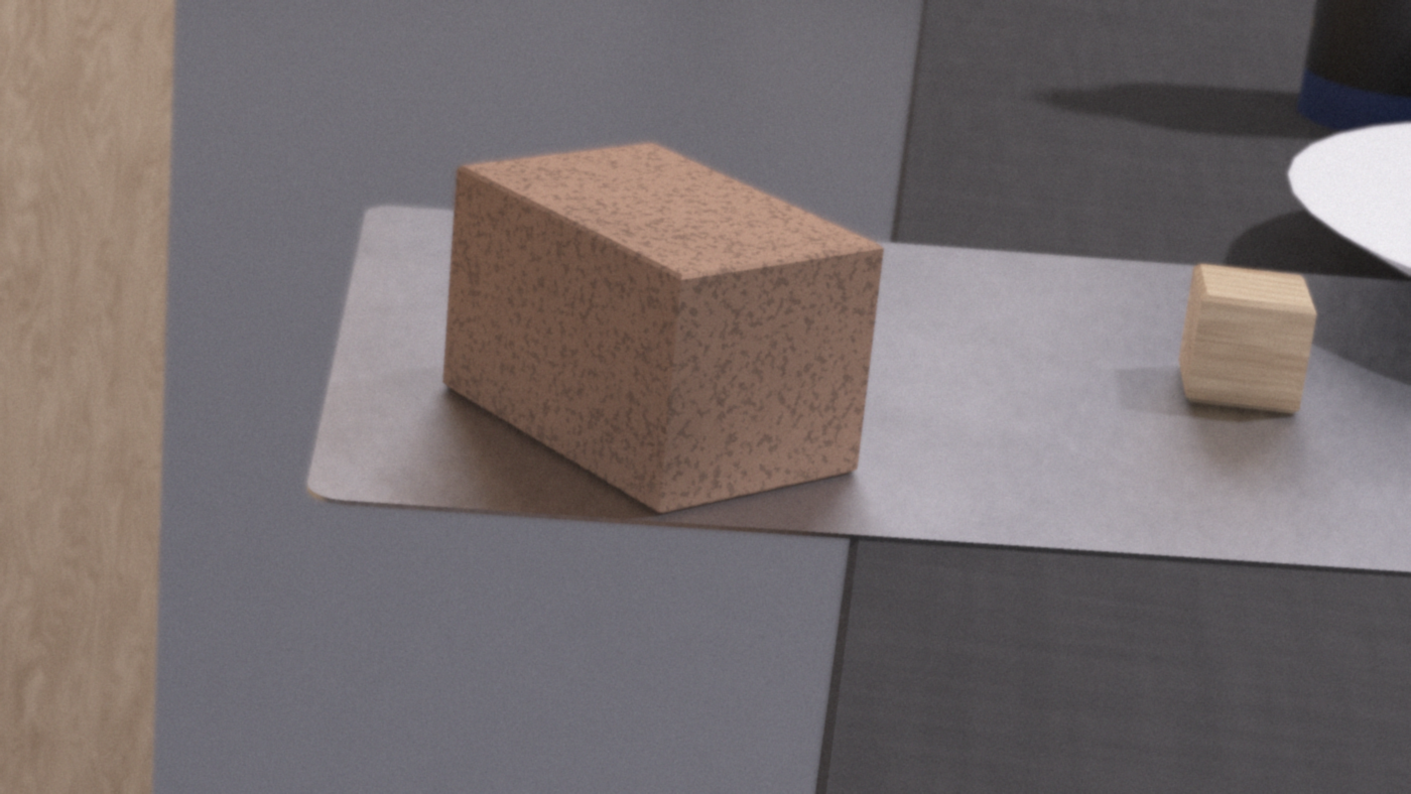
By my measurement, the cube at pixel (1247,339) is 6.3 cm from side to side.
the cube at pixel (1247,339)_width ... 6.3 cm
